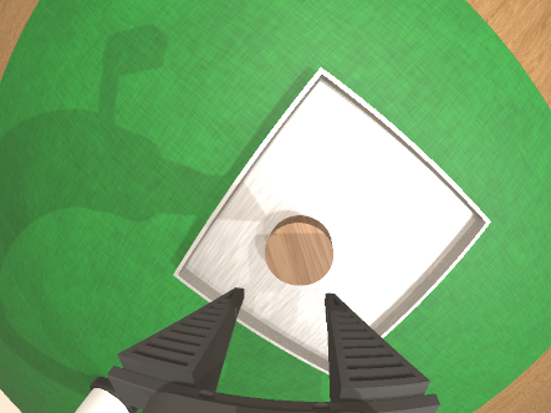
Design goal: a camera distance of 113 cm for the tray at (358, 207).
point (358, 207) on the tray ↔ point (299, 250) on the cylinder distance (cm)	6
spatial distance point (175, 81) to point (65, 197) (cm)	19.2
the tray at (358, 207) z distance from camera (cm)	22.4
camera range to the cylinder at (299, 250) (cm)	21.8
